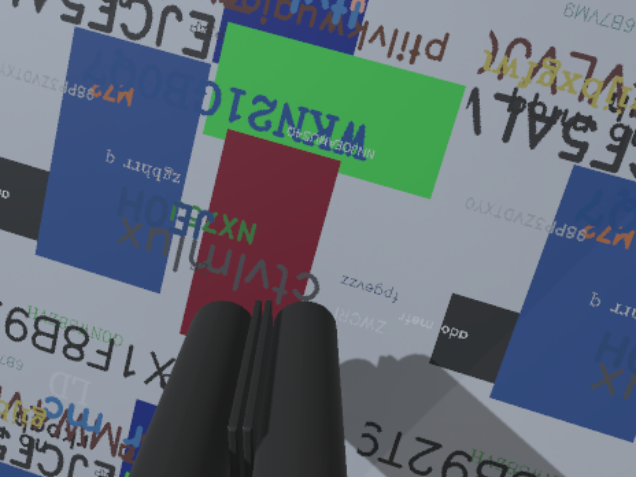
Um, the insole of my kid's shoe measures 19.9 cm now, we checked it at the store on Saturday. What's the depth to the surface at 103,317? I'd say 15 cm.
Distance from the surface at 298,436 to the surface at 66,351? They're about 9.7 cm apart.
